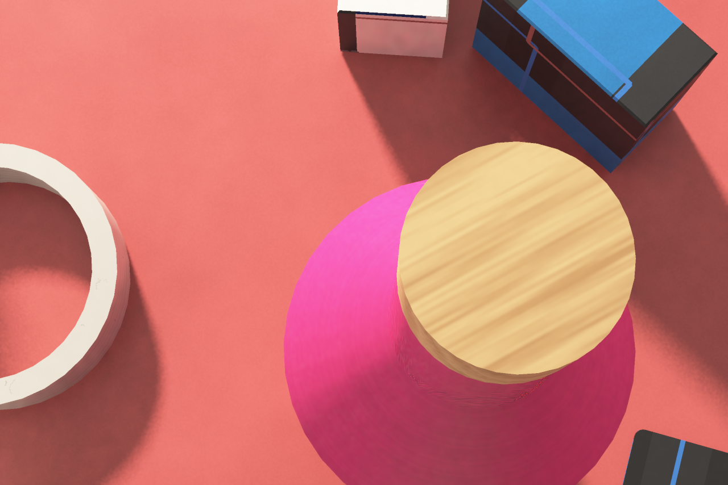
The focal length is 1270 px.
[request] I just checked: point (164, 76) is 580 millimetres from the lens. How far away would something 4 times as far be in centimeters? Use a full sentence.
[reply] It works out to 232 centimeters.
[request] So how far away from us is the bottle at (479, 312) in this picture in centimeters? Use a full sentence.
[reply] The range from the camera to the bottle at (479, 312) is 19.2 centimeters.
